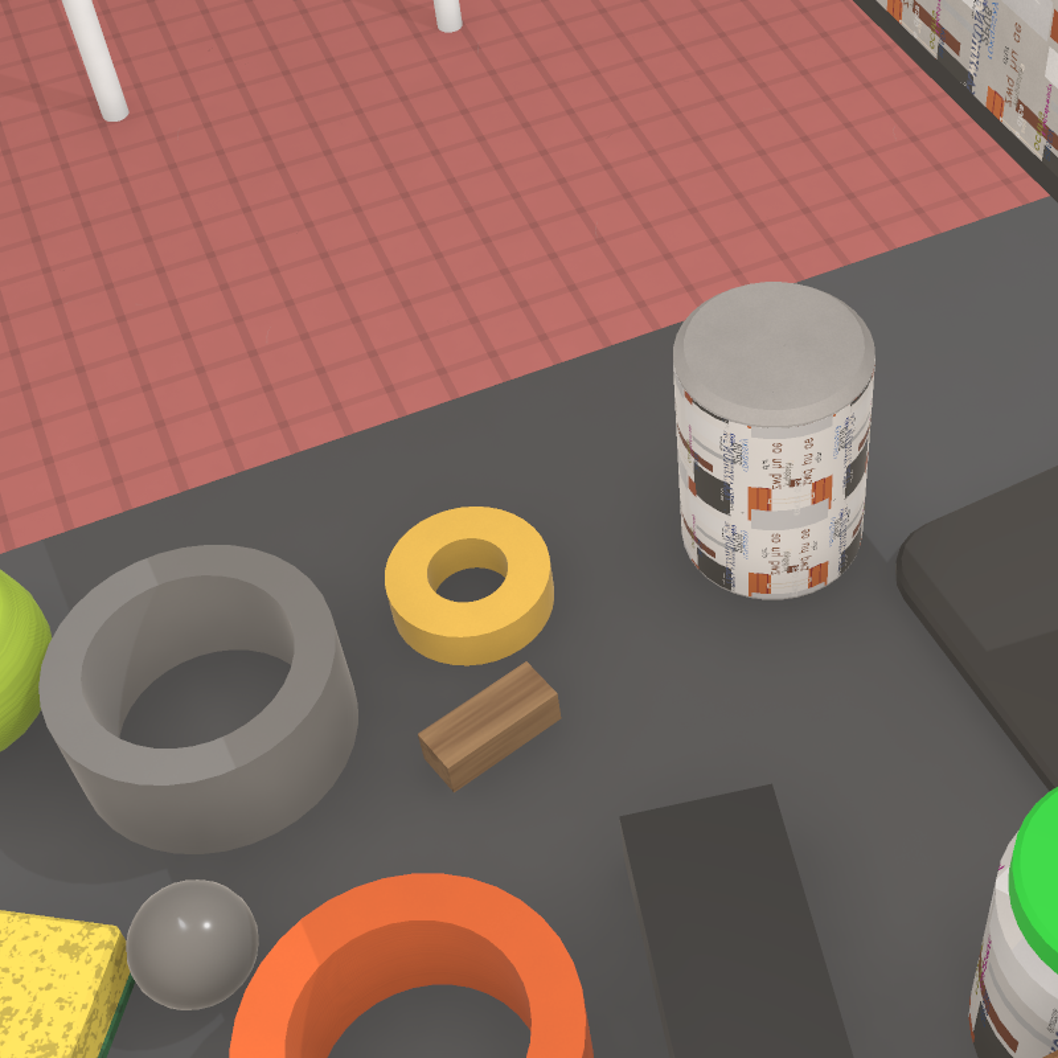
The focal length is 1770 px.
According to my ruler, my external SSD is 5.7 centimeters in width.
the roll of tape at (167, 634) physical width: 10.1 centimeters
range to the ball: 57.6 centimeters
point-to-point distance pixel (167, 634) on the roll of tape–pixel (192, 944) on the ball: 14.6 centimeters
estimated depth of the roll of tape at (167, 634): 68 centimeters
